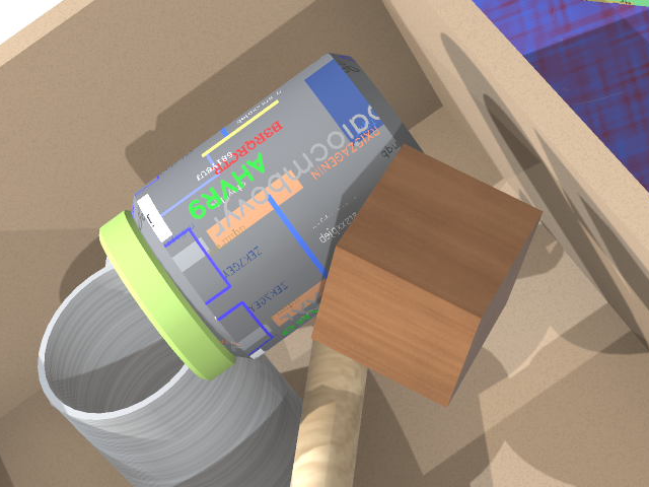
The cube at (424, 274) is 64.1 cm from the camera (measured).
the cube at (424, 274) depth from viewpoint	64.1 cm
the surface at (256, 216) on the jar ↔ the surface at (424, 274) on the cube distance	8.7 cm
